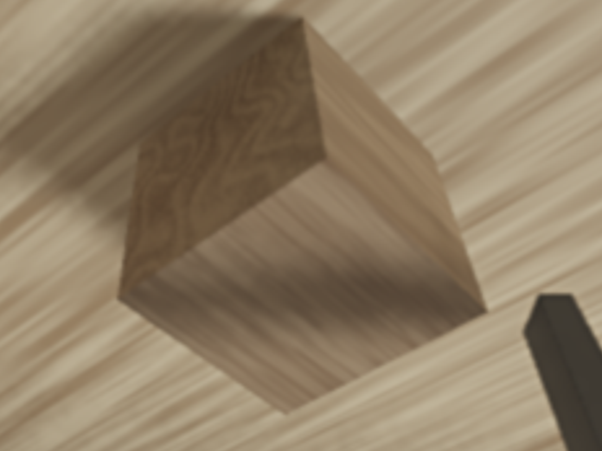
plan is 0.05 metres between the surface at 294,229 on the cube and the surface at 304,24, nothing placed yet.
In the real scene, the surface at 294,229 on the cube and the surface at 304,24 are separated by 0.04 metres, point to point.
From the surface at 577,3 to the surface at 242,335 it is 0.08 metres.
